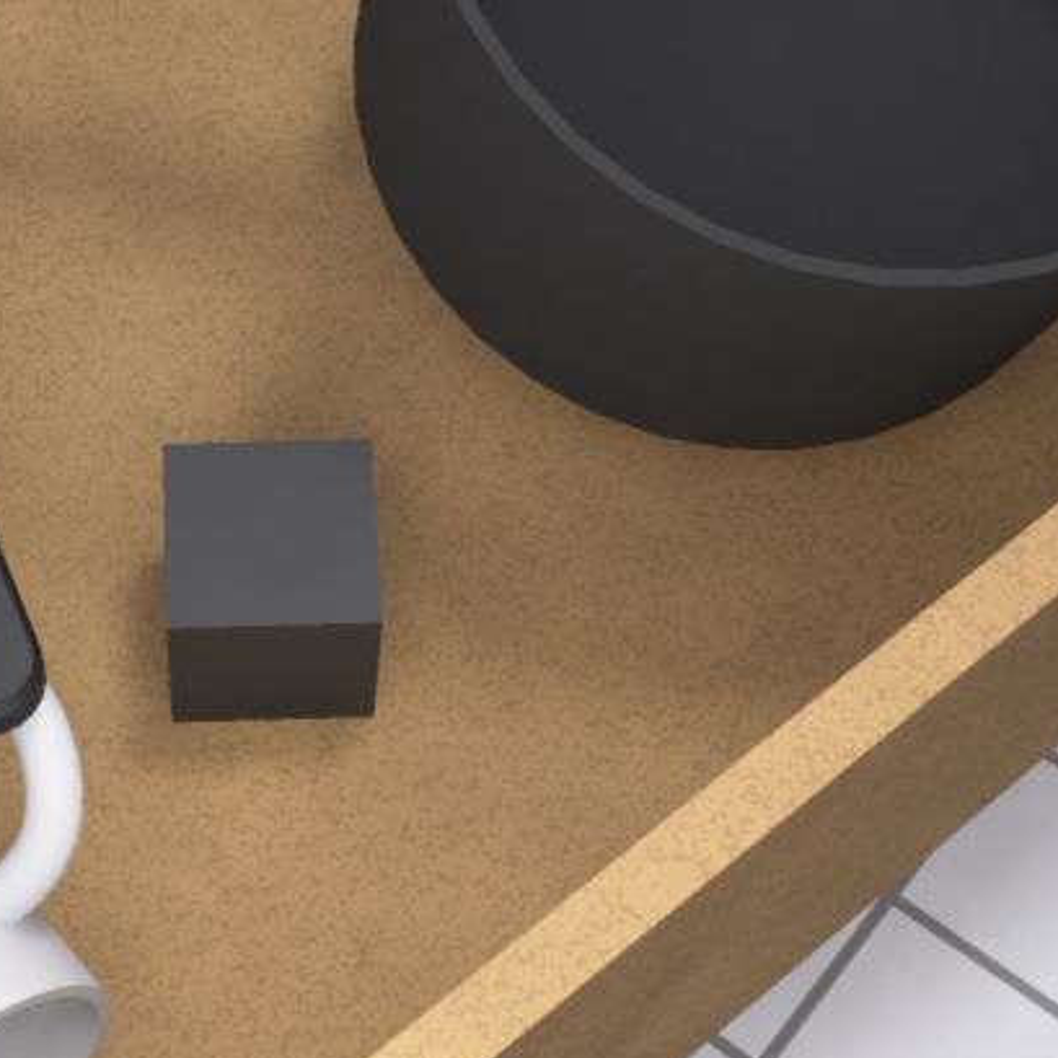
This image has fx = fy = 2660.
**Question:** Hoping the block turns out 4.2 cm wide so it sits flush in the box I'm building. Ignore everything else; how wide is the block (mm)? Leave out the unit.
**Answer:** 41

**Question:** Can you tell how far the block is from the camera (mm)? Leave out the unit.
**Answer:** 514

